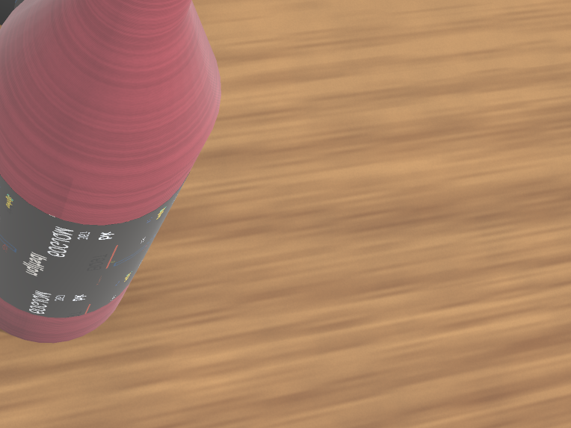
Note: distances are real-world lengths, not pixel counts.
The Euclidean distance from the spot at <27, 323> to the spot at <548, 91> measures 32 centimetres.
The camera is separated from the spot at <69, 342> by 55 centimetres.
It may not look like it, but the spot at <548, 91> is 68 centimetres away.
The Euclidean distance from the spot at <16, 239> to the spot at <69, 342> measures 12 centimetres.
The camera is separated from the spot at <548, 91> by 68 centimetres.
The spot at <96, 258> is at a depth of 45 centimetres.
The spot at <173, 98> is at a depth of 37 centimetres.
